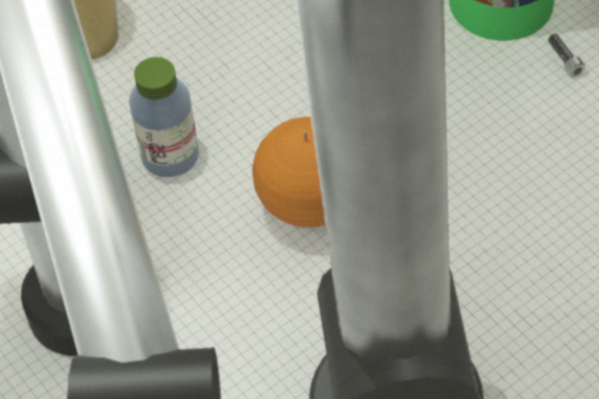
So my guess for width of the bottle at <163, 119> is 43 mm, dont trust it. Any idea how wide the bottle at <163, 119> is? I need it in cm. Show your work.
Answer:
Distance ≈ 113.4 cm
Endpoints: (134, 122), (192, 111)
Span in pixels = √((192 − 134)² + (122 − 111)²) = 59 px
Focal length ≈ 1540 px
Actual span = distance × span in pixels ÷ focal length = 113.4 × 59 ÷ 1540 = 4.3 cm
